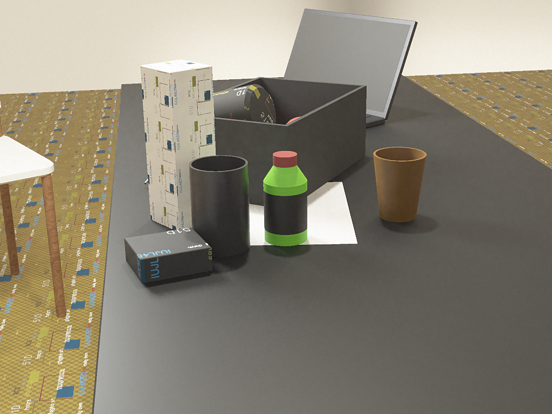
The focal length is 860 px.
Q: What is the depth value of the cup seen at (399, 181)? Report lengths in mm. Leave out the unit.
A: 1119
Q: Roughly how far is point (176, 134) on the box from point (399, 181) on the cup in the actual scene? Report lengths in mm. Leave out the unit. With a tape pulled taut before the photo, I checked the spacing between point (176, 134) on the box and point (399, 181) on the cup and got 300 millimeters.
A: 300
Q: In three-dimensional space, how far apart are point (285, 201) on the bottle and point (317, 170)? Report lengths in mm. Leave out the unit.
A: 237
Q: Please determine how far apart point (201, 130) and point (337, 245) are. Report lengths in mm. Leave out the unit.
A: 232
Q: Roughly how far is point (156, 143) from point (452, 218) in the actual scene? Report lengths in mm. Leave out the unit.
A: 414
